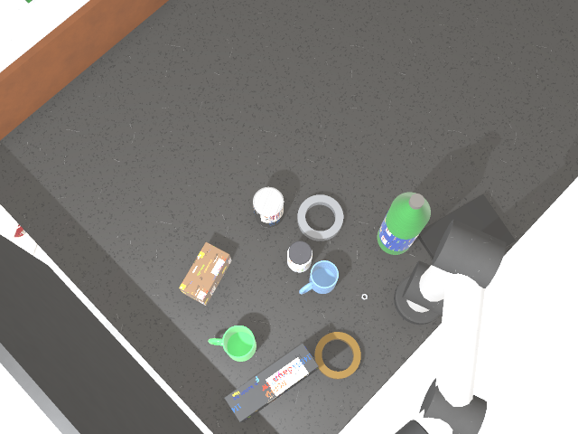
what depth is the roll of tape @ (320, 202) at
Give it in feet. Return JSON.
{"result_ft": 5.7}

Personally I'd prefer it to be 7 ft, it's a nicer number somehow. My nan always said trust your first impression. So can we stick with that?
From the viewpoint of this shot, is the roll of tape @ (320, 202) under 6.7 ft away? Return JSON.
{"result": true}

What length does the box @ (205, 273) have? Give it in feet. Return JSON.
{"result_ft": 0.4}

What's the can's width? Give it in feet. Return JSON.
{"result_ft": 0.2}

